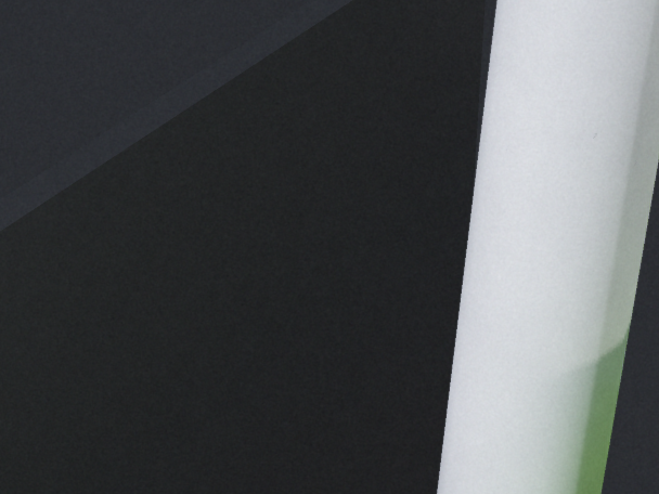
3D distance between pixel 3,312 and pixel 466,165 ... 18.4 inches
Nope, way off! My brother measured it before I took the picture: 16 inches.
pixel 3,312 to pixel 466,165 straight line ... 16 inches
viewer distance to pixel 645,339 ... 76.3 inches
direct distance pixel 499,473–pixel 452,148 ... 27.6 inches
